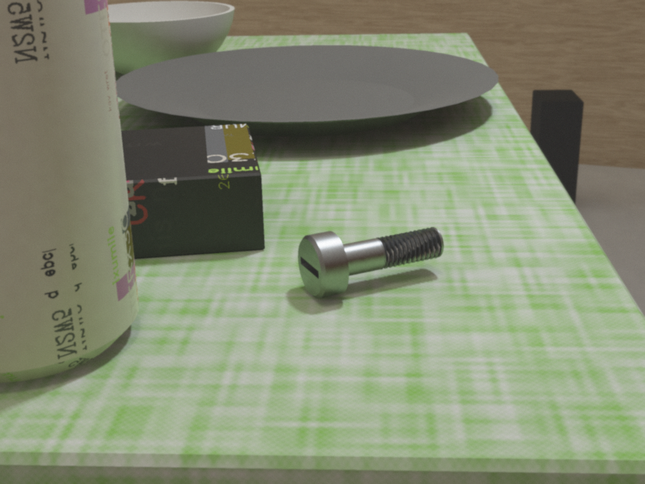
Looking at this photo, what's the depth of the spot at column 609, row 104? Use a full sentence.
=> The camera is separated from the spot at column 609, row 104 by 308.1 centimetres.
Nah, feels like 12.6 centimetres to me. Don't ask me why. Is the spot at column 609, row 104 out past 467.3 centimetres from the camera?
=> no
